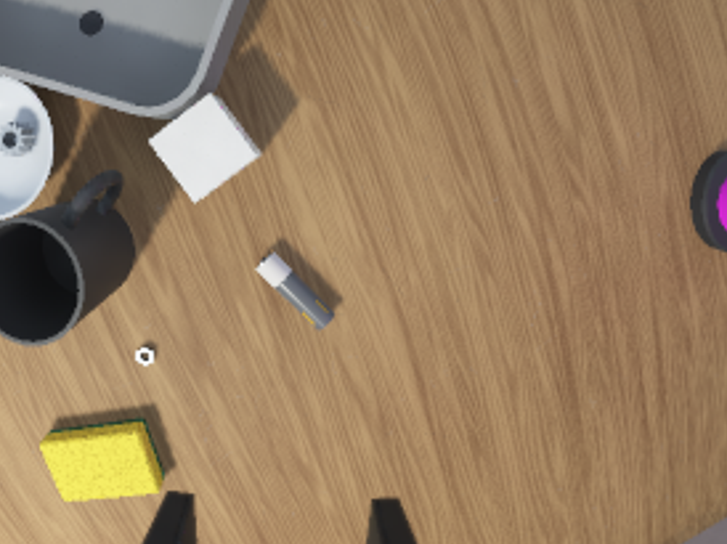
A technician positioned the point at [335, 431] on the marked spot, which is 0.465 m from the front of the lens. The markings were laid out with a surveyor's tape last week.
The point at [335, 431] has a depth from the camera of 0.465 m.
